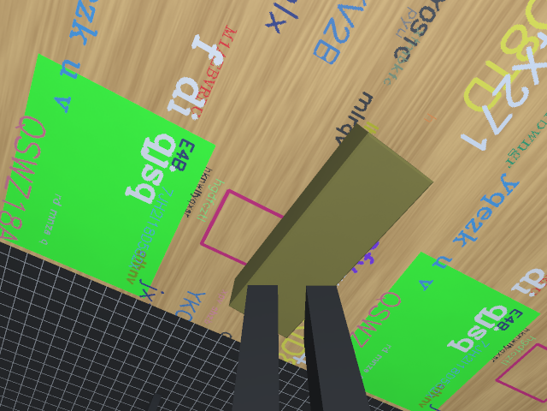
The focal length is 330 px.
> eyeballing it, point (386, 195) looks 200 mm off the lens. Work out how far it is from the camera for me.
Approximately 156 mm.
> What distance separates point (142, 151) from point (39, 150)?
Approximately 56 mm.
